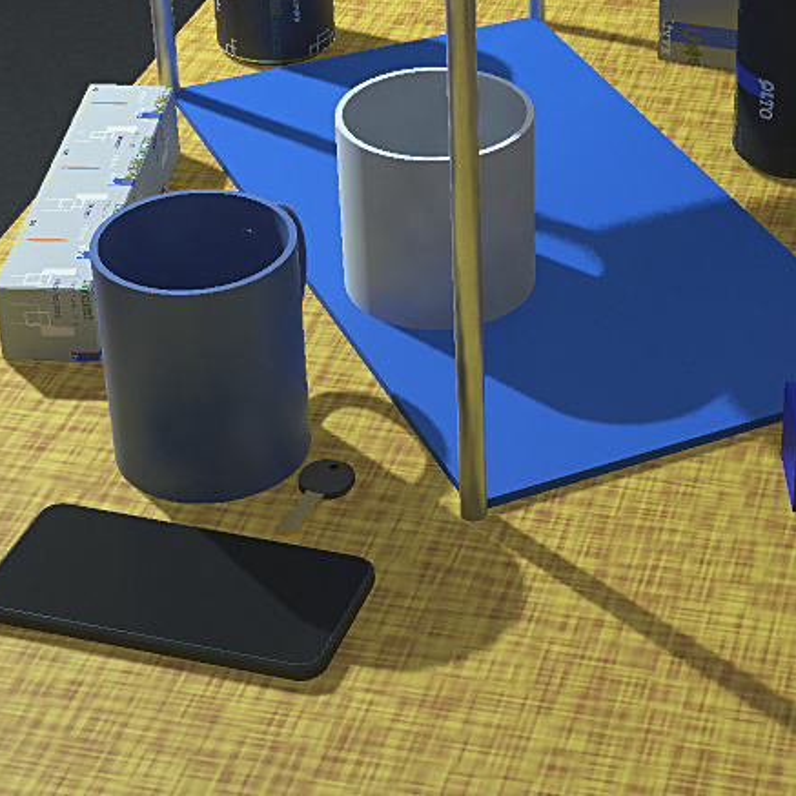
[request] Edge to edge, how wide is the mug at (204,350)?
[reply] Maybe 8 centimeters.
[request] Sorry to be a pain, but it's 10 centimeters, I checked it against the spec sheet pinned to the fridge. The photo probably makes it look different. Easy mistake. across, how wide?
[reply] 10 centimeters wide.
